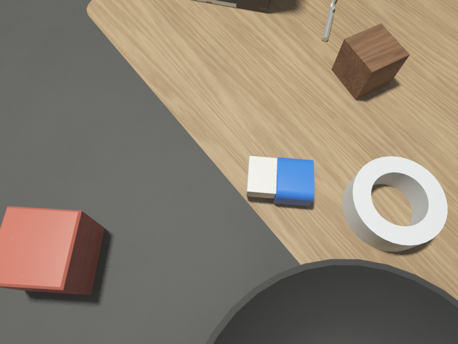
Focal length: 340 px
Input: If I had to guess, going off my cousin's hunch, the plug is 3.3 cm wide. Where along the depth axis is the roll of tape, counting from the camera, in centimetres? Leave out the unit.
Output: 20.4
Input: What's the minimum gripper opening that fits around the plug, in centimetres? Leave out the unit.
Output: 2.7
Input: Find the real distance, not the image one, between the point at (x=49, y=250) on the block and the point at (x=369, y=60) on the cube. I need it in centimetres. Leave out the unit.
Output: 21.1
